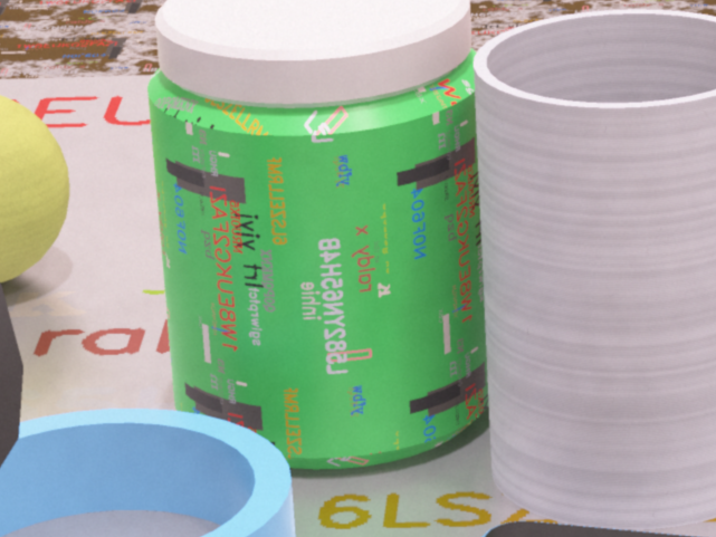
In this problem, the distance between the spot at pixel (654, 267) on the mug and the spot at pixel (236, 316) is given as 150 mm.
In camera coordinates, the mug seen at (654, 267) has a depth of 1039 mm.
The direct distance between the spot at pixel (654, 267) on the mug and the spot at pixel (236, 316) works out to 150 mm.
